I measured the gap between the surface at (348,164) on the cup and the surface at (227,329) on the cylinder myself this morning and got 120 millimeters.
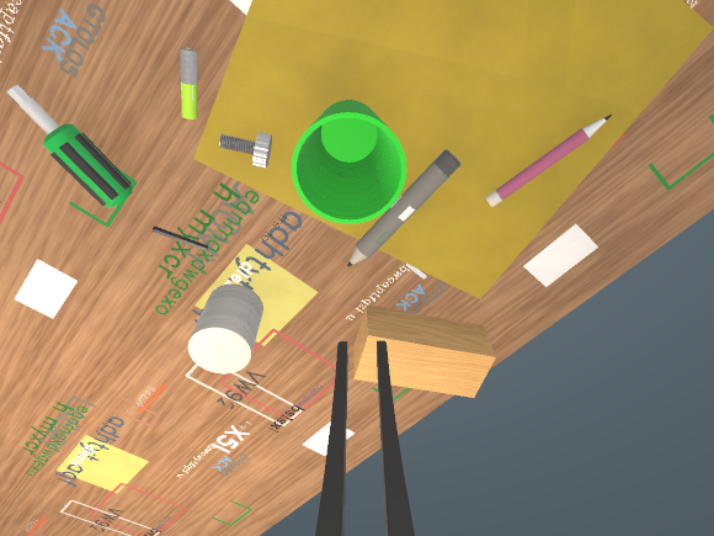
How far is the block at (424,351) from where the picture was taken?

295 millimeters

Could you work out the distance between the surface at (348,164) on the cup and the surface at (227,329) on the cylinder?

120 millimeters

